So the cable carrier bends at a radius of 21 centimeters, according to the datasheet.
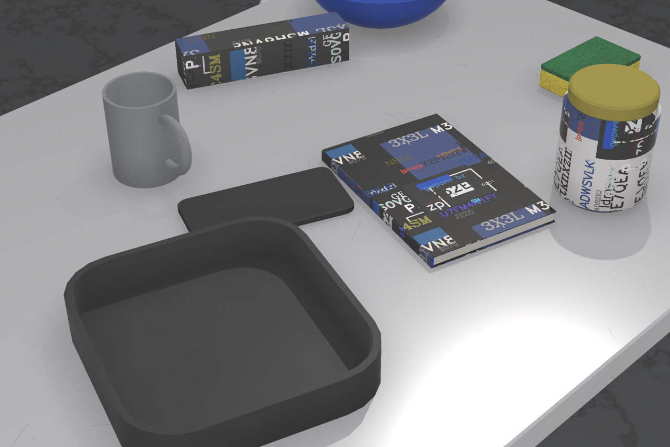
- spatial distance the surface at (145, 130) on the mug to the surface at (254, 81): 22.6 centimeters.
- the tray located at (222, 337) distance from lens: 96.7 centimeters.
